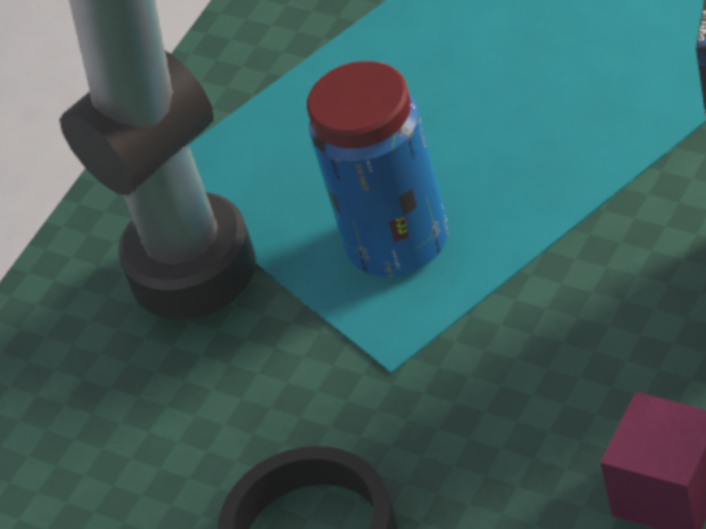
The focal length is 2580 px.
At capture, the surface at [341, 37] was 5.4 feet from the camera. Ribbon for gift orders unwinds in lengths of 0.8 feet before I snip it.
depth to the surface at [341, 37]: 5.4 feet.
